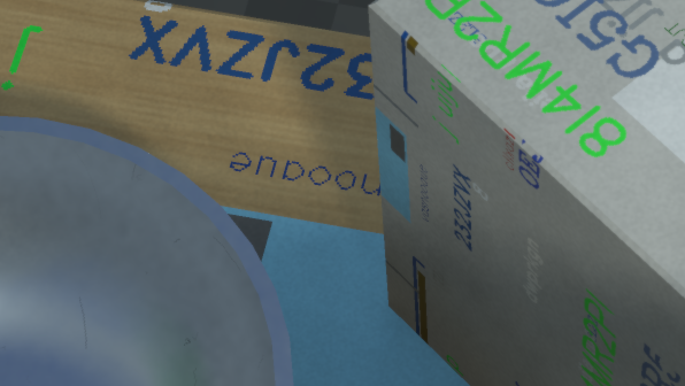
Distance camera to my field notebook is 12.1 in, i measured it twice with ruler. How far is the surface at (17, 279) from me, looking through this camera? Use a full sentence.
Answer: The depth of the surface at (17, 279) is 19.8 in.
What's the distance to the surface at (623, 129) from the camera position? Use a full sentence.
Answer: The camera sees the surface at (623, 129) at a depth of 16.1 in.
